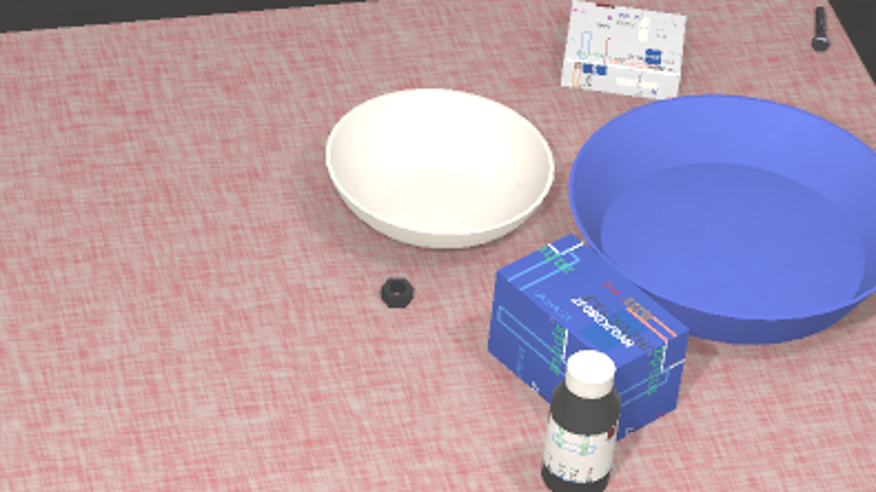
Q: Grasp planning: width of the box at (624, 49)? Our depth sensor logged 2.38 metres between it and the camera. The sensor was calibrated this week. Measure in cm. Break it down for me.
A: Distance ≈ 238.0 cm (from the question)
Opposite edges: (566, 42), (682, 59)
Apparent span = √((682 - 566)² + (59 - 42)²) = 117 px
Focal length ≈ 3240 px
Physical span = distance × apparent span / focal length = 238.0 × 117 / 3240 = 8.6 cm
